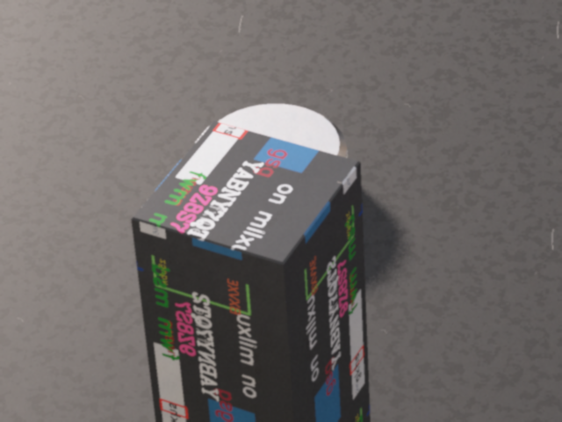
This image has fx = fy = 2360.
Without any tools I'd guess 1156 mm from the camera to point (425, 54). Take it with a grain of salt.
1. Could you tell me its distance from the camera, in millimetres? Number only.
1444
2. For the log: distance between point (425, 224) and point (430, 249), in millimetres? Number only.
21
